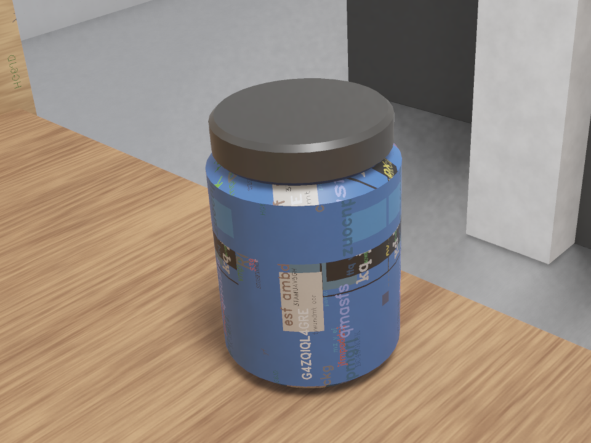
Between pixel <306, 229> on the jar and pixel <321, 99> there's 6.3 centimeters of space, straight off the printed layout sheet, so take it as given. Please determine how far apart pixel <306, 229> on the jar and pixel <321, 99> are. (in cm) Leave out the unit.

6.3

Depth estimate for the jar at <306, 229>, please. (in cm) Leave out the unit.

34.5

